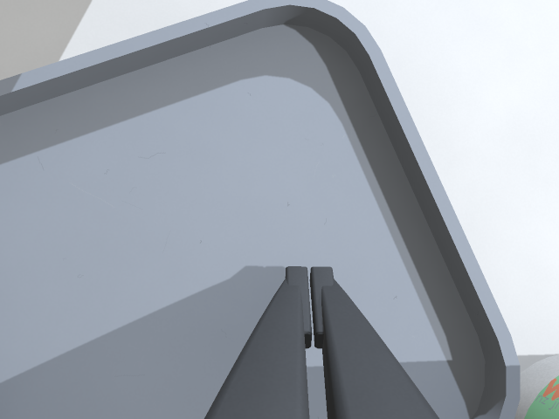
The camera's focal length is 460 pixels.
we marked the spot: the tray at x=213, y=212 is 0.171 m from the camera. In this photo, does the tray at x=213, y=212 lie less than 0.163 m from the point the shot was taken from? no
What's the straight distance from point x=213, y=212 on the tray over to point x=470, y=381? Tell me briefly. From point x=213, y=212 on the tray to point x=470, y=381 it is 0.116 m.
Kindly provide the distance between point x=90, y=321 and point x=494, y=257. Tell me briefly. A straight line from point x=90, y=321 to point x=494, y=257 would be 0.157 m long.
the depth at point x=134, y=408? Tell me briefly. In camera coordinates, point x=134, y=408 has a depth of 0.159 m.
